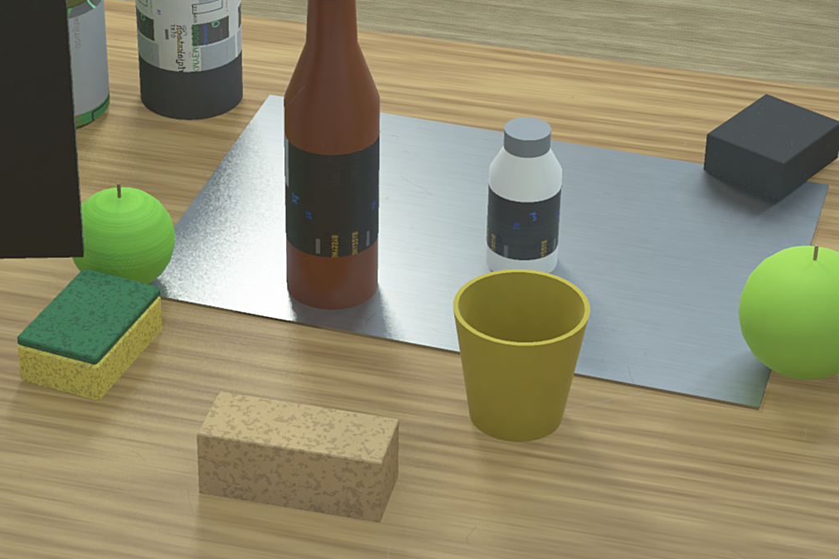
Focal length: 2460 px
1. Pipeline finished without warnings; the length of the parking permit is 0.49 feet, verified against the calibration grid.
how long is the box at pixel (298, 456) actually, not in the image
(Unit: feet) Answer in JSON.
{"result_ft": 0.4}
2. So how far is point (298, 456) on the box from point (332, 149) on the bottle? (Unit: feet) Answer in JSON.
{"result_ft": 0.7}
